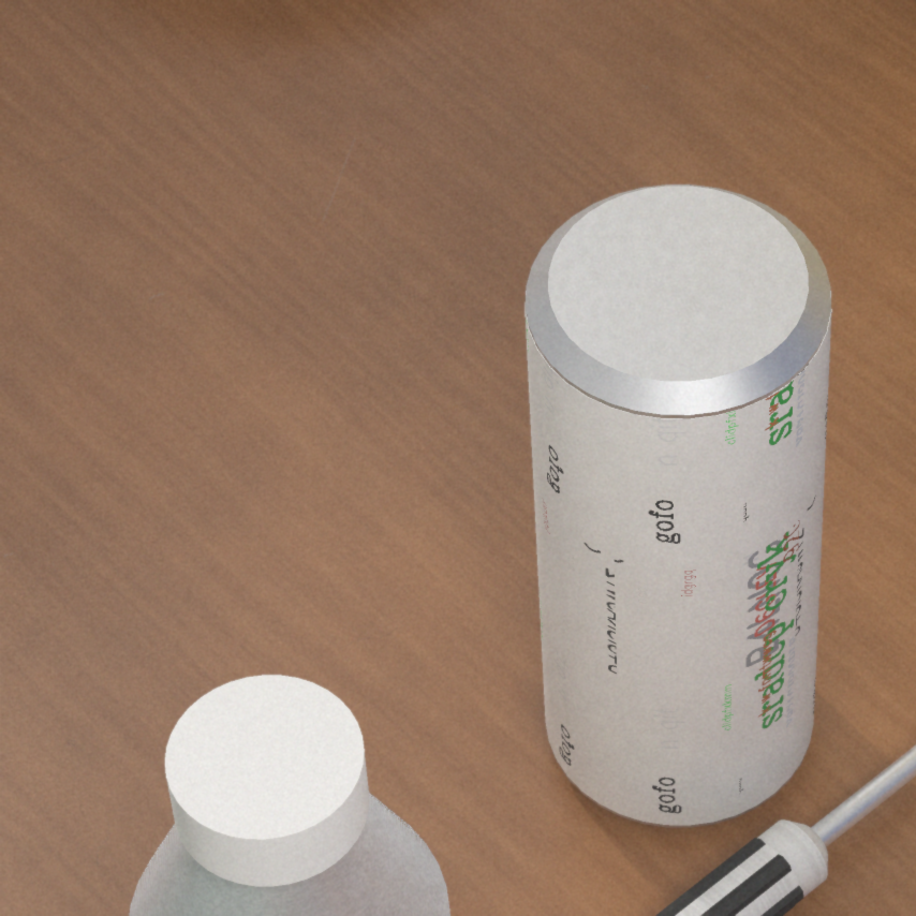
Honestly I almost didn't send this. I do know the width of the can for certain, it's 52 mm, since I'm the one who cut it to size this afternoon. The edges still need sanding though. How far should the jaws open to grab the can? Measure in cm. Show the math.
Physical size = 5.2 cm (from the question)
Answer: 5.2 cm
